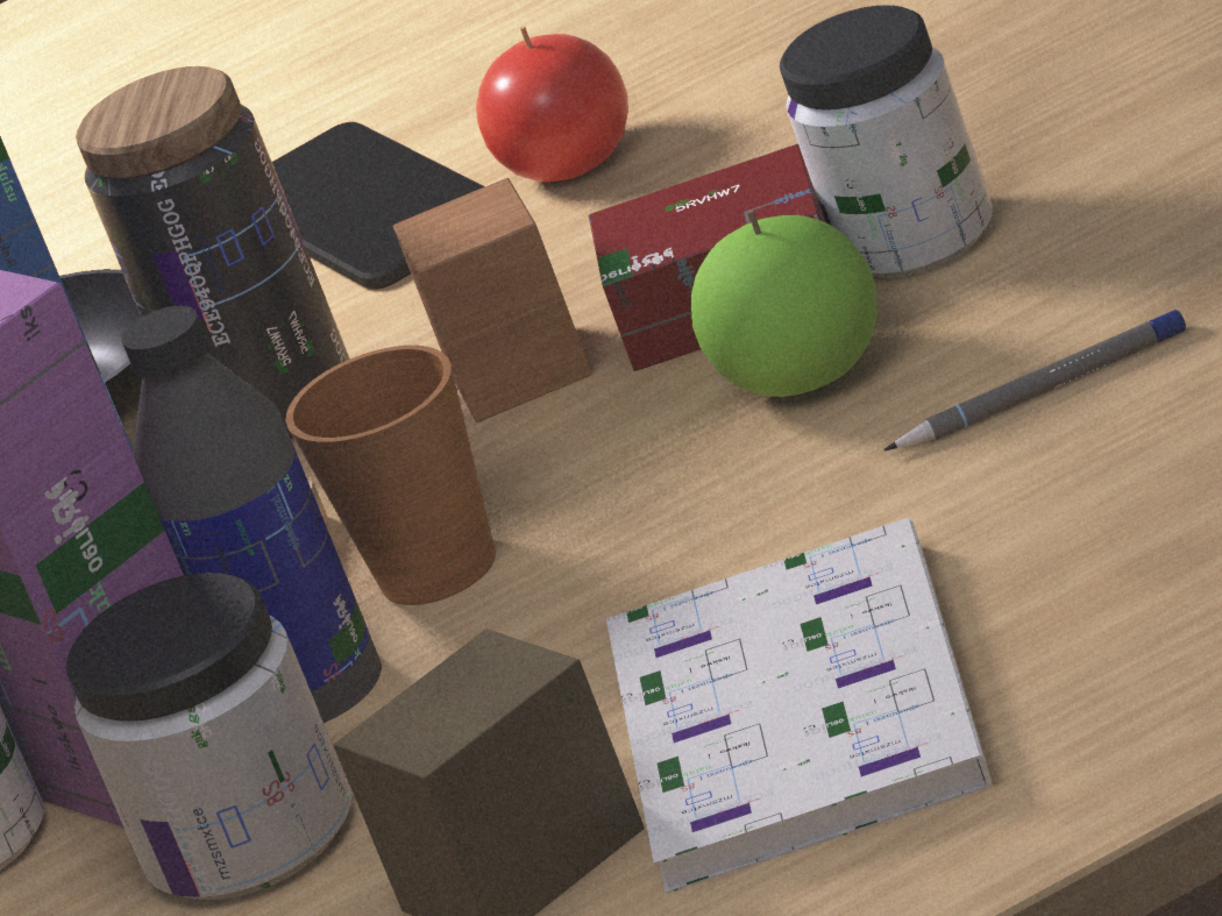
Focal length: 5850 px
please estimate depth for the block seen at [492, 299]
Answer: roughly 2.38 m
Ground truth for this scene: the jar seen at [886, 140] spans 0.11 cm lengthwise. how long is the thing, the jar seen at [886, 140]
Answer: Roughly 0.11 m. The 0.11 cm figure must have the wrong number or unit.
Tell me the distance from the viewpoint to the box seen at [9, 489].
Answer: roughly 2.16 m
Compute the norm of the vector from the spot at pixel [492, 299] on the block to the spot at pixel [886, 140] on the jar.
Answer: roughly 0.17 m
